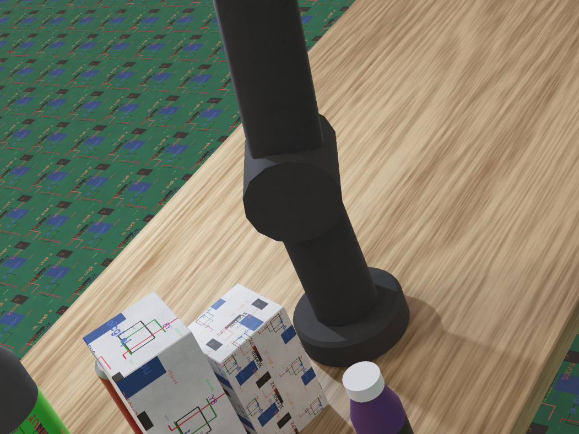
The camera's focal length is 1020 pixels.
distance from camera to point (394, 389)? 94.1 cm
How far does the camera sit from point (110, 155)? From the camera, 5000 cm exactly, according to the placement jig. 5000 cm can't be right. It looks like about 282.8 cm.
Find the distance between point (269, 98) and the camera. 82.9 cm
